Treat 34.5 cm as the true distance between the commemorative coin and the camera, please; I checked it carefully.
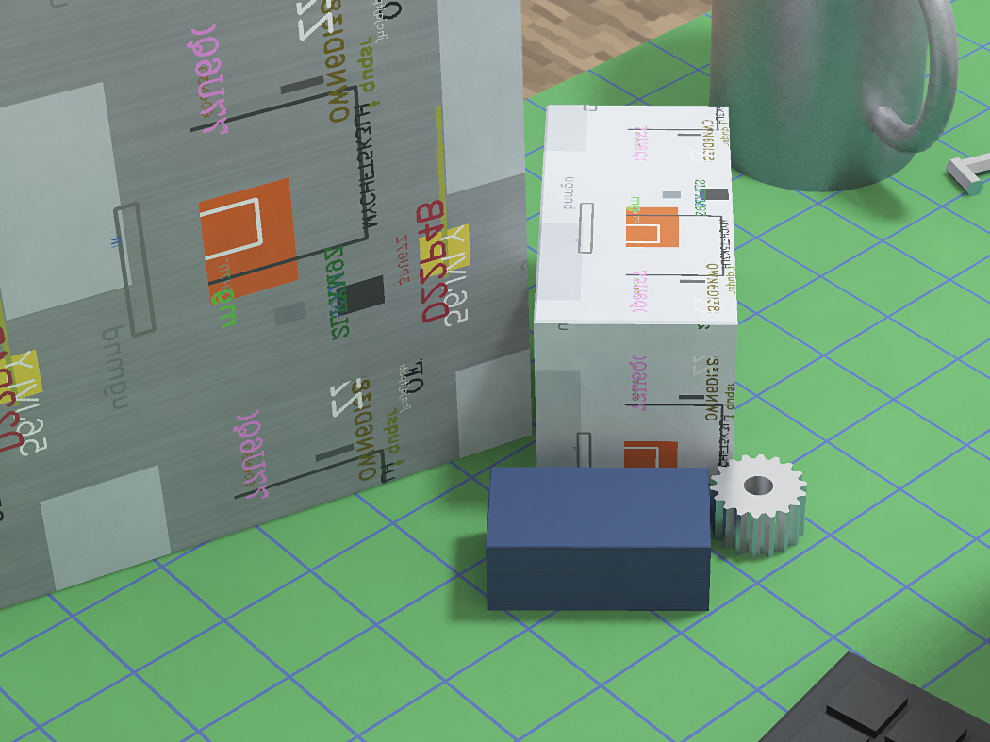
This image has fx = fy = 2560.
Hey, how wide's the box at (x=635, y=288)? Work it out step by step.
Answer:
Distance ≈ 75.8 cm
Endpoints: (535, 298), (736, 300)
Size in pixels = √((736 - 535)² + (300 - 298)²) = 201 px
Real size = distance × size in pixels / focal length = 75.8 × 201 / 2560 = 6.0 cm
